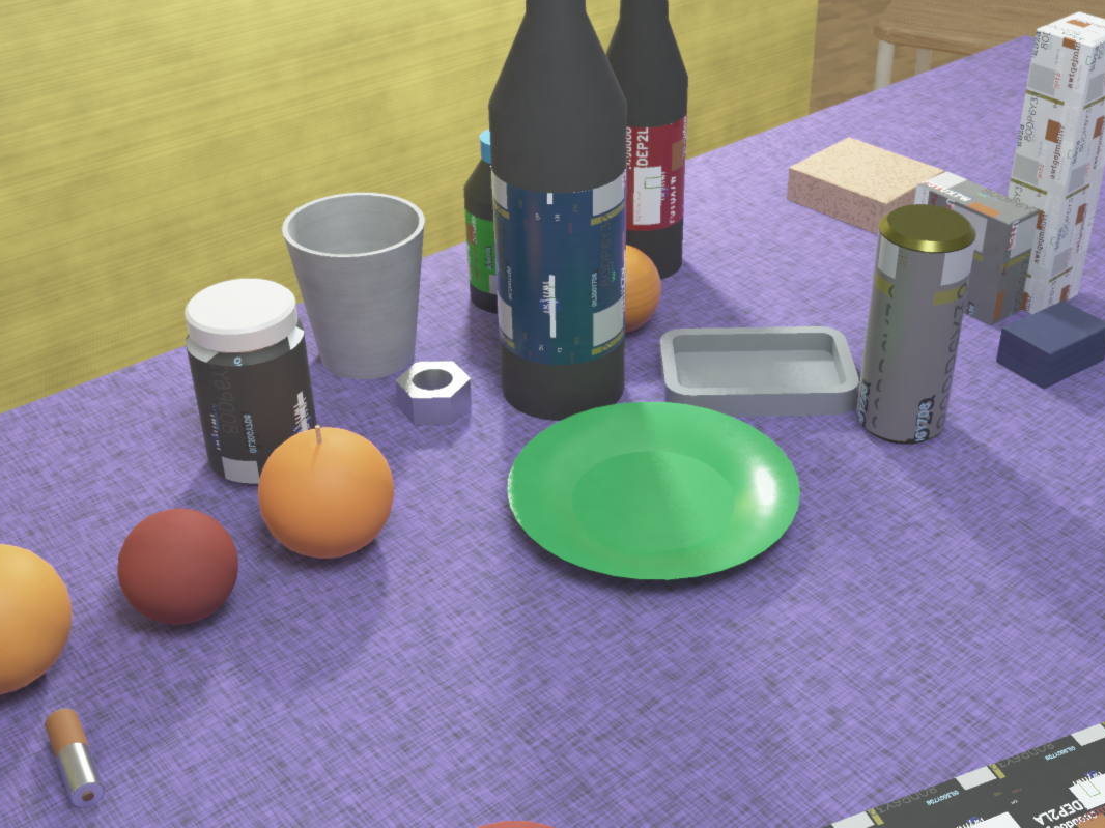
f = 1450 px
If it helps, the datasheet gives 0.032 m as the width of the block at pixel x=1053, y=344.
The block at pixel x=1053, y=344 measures 0.032 m across.
